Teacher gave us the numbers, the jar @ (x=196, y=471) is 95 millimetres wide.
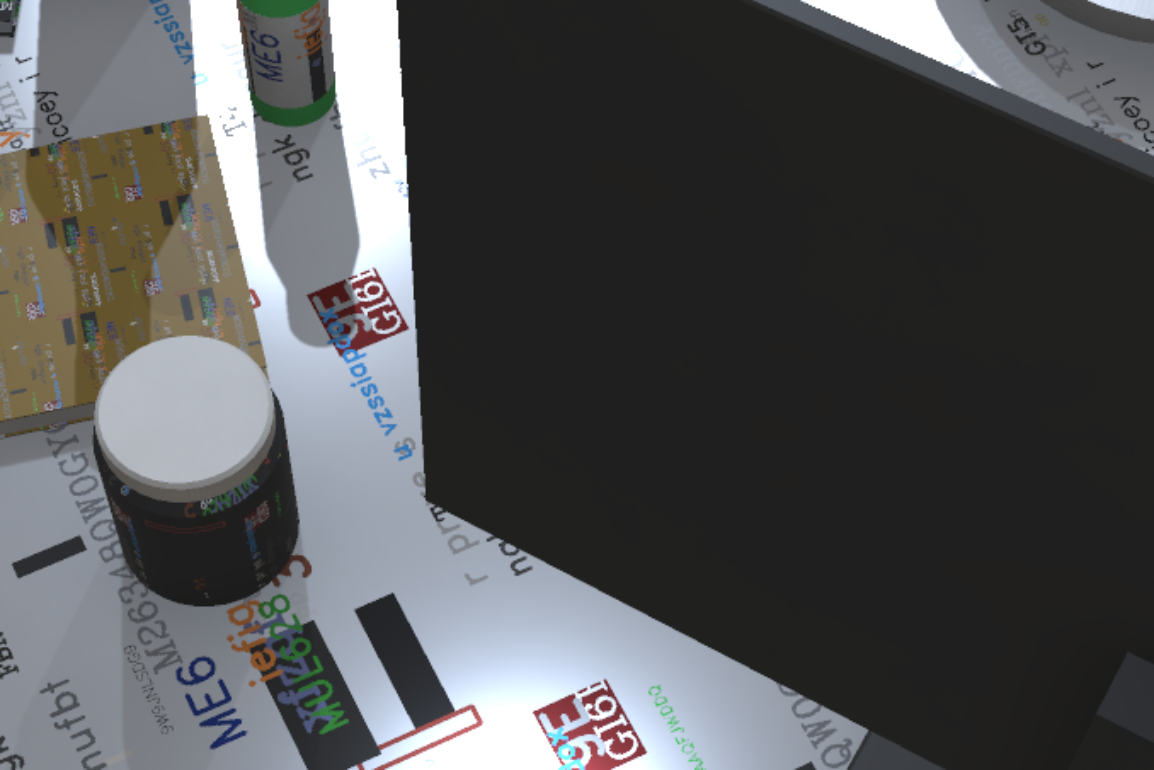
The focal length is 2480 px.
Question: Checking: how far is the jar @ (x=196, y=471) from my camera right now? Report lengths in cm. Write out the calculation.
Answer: Actual size ≈ 9.5 cm, as given
Edges: (108, 496), (286, 445)
Size in the image = sqrt((286 - 108)^2 + (496 - 445)^2) = 185 px
Depth = focal length * actual size / size in the image = 2480 * 9.5 / 185 = 127.4 cm
